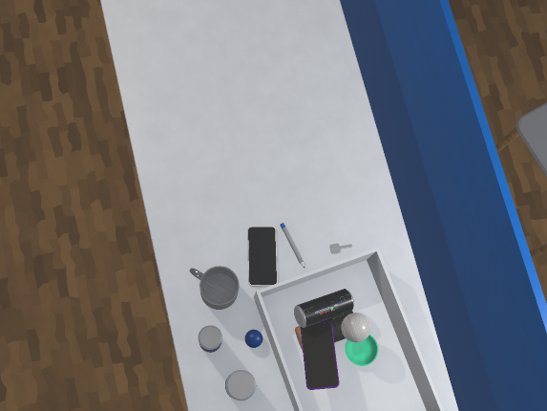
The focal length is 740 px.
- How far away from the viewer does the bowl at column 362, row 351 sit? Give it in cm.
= 176
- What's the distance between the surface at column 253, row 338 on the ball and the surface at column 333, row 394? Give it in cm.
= 23
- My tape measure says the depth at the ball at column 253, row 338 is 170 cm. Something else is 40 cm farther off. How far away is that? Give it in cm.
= 210
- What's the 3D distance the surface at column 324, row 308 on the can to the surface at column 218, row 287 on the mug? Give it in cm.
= 27
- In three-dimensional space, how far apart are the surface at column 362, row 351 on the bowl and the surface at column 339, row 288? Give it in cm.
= 16
